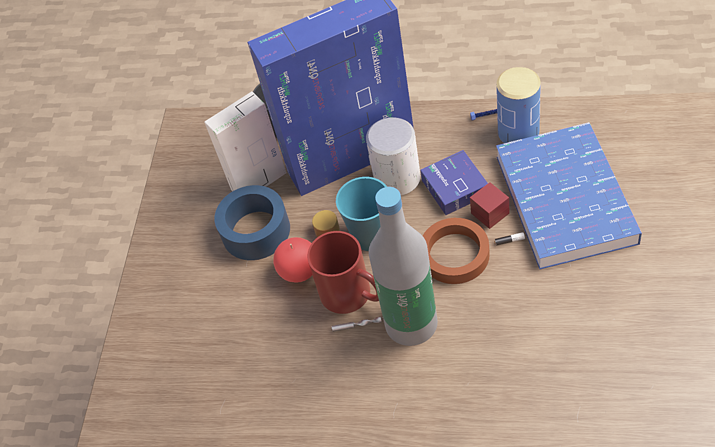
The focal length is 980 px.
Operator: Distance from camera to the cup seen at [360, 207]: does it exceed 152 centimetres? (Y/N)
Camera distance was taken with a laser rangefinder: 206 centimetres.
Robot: Y.
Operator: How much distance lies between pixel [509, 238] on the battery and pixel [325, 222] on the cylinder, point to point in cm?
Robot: 39
